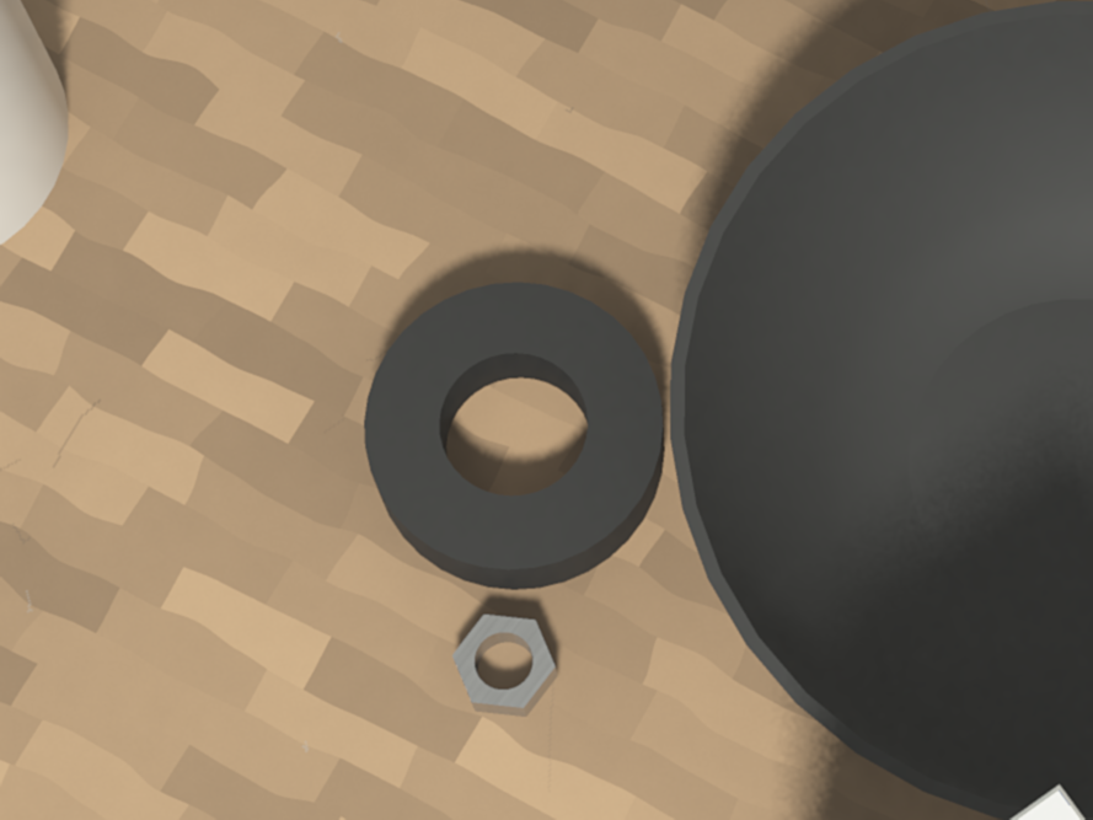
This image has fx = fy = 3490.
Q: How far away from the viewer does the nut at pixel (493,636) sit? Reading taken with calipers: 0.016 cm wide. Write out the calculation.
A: 0.016 cm can't be right, so I'll go by the picture.
Physical span ≈ 1.9 cm
Edges: (464, 682), (546, 648)
Apparent span = √((546 - 464)² + (682 - 648)²) = 89 px
Depth = focal length × physical span / apparent span = 3490 × 1.9 / 89 = 74.5 cm
